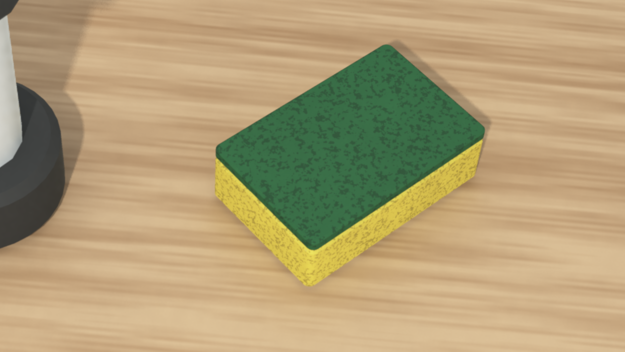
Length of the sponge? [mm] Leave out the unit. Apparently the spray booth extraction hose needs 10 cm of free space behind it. 105
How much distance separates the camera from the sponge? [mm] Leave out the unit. 651
